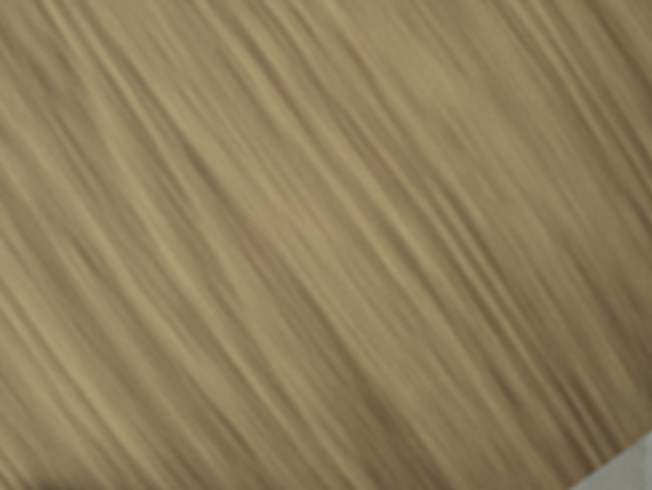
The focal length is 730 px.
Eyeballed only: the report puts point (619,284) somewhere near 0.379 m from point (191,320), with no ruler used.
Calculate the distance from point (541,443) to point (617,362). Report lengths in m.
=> 0.017 m
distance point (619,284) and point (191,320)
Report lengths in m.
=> 0.064 m
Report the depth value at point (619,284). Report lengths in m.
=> 0.103 m
